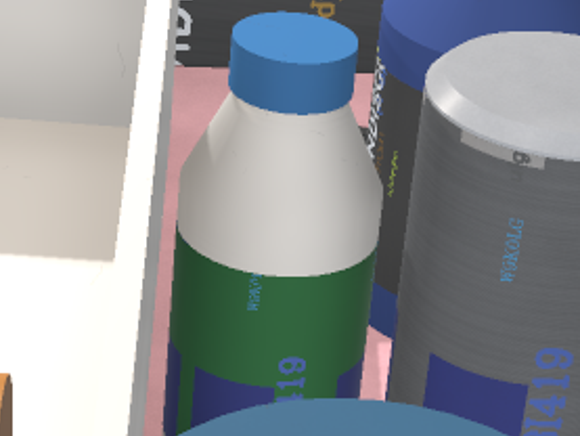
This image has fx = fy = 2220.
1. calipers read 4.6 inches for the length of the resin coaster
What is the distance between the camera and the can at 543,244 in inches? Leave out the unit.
20.2
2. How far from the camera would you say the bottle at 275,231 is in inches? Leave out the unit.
20.6
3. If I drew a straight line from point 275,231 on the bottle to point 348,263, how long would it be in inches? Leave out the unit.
0.9
